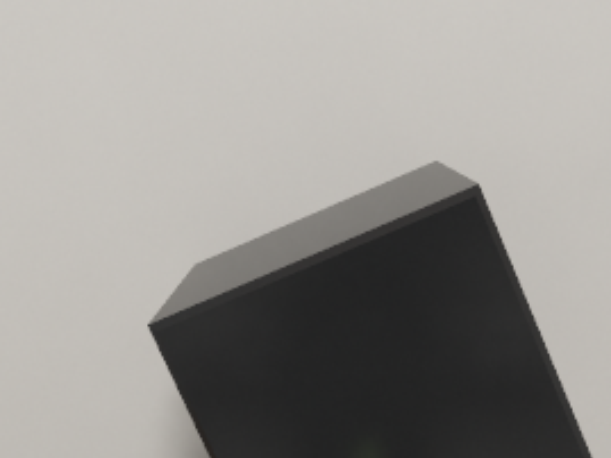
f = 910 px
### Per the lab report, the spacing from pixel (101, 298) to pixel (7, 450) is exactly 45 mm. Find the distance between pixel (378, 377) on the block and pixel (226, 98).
Roughly 83 mm.

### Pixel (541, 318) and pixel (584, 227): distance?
Roughly 23 mm.

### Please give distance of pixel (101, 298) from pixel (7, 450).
45 mm.

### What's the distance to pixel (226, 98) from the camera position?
Roughly 209 mm.

